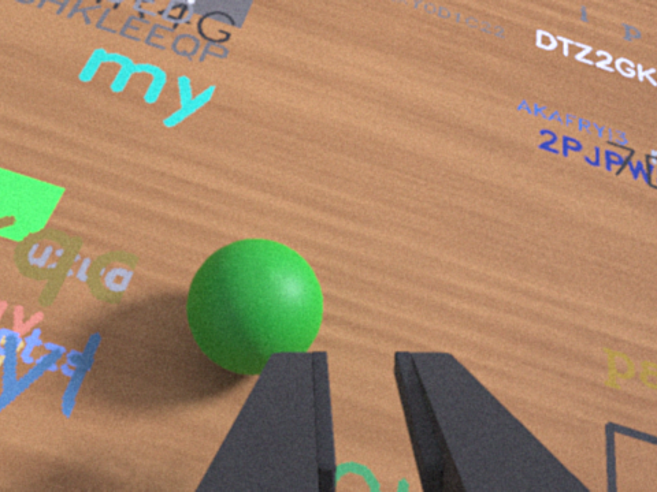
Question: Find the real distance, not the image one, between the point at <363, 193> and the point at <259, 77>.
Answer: My estimate is 1.7 in.

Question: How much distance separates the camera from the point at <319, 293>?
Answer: 5.2 in.

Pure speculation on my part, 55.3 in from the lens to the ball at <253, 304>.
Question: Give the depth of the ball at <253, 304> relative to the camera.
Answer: About 4.8 in.

